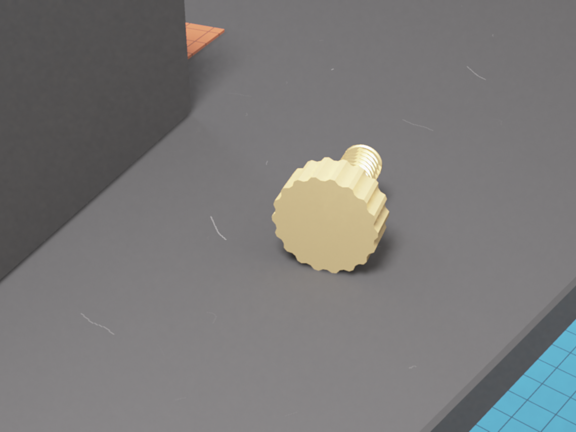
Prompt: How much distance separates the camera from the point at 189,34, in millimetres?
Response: 650 millimeters

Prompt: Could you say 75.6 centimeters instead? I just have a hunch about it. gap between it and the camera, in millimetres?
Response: 650 millimeters

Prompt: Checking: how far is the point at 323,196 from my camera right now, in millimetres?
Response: 401 millimeters

